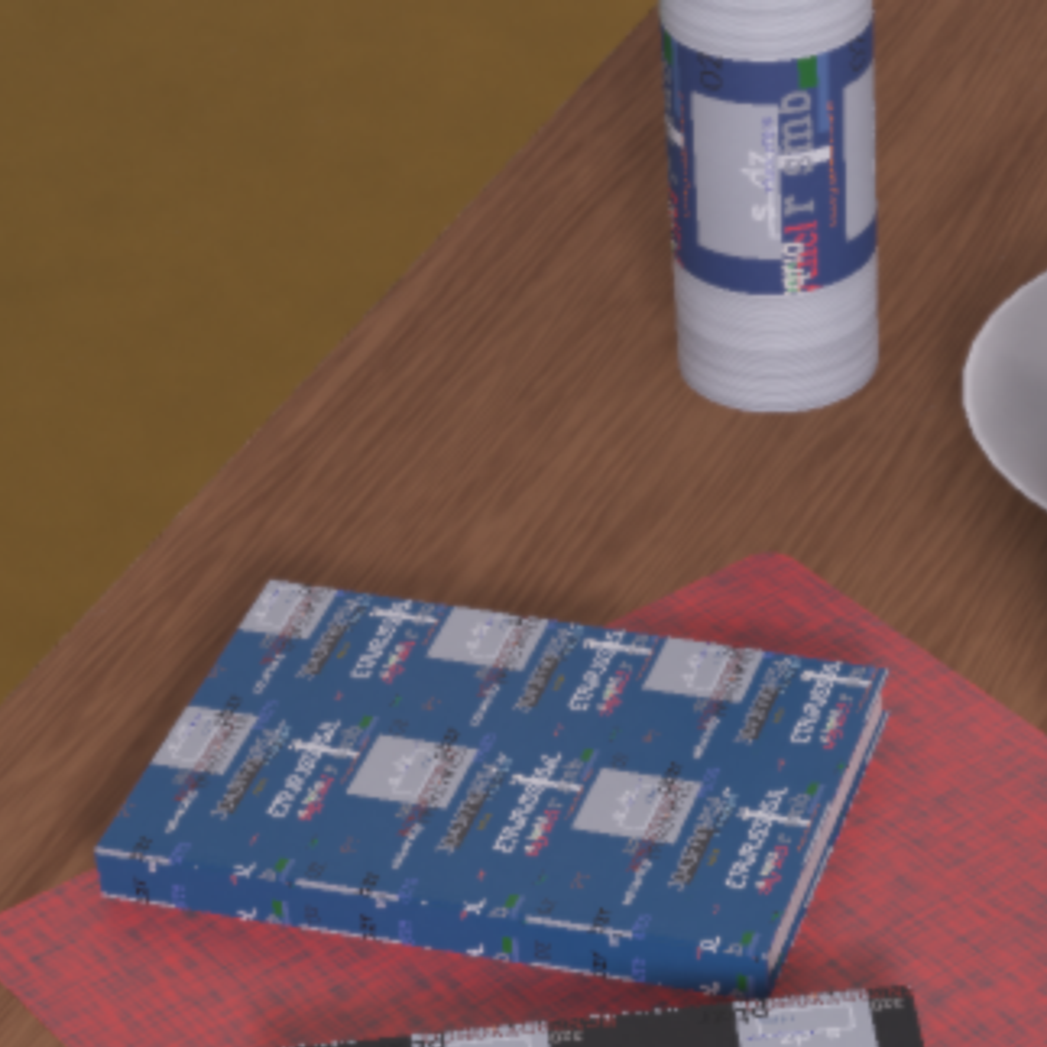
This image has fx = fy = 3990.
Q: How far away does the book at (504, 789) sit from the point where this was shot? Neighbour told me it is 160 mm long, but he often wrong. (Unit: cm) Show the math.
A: Physical size ≈ 17.6 cm
Opposite edges: (173, 732), (833, 836)
Size in the image = sqrt((833 - 173)^2 + (836 - 732)^2) = 668 px
Depth = focal length * physical size / size in the image = 3990 * 17.6 / 668 = 105.1 cm
